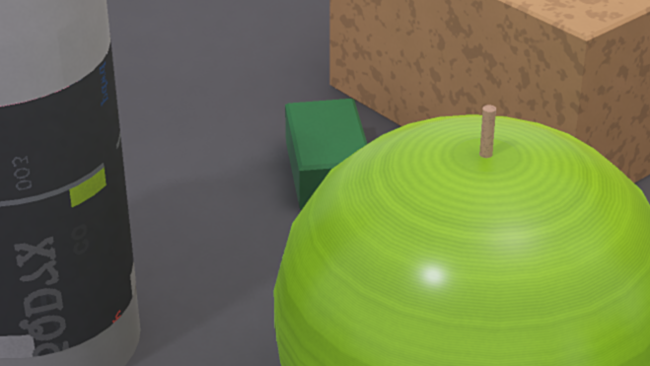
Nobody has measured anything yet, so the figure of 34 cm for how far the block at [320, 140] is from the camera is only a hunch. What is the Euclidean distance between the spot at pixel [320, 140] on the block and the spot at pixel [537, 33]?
Roughly 6.7 cm.
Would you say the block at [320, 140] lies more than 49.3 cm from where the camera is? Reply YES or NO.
NO.
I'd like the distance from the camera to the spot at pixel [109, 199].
Roughly 30.9 cm.
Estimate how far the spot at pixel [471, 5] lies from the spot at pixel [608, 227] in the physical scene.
Roughly 13 cm.
